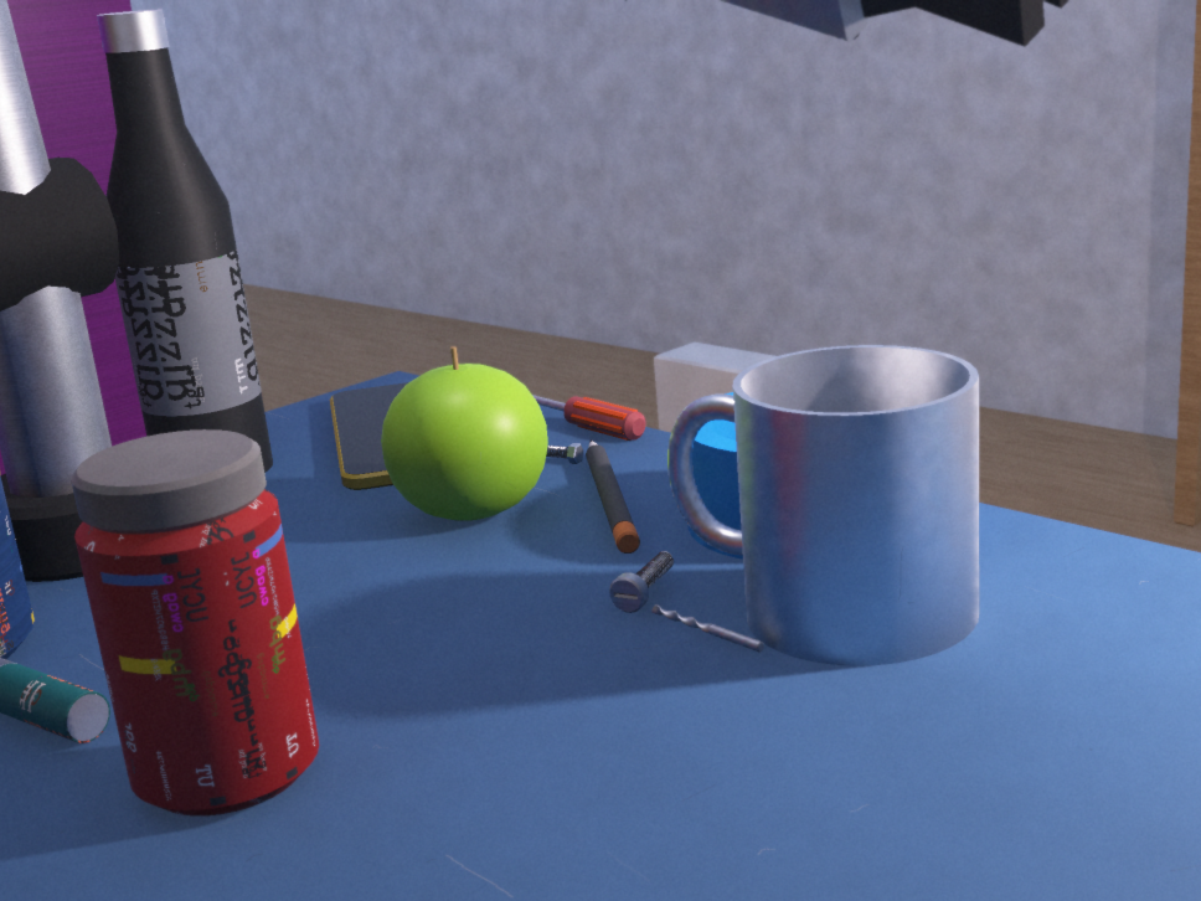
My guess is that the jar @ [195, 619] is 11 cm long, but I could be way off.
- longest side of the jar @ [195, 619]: 12 cm.
